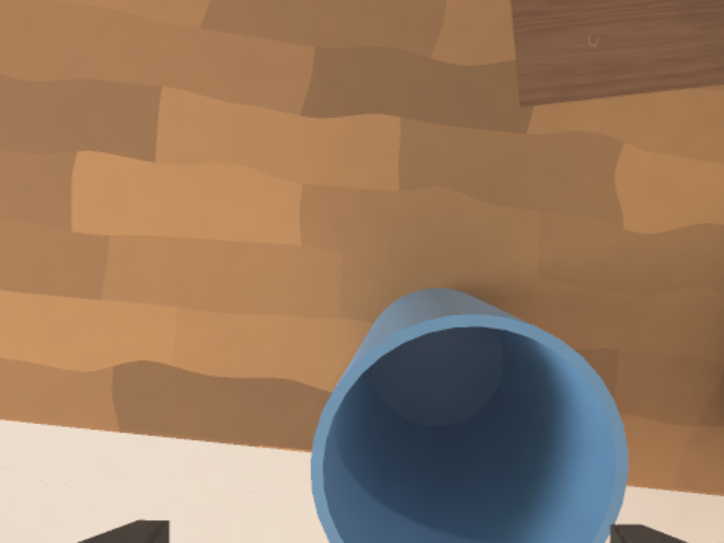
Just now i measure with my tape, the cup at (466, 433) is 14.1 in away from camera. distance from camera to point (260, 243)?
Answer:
Around 14.4 in.
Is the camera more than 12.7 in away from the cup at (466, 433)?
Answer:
Yep.
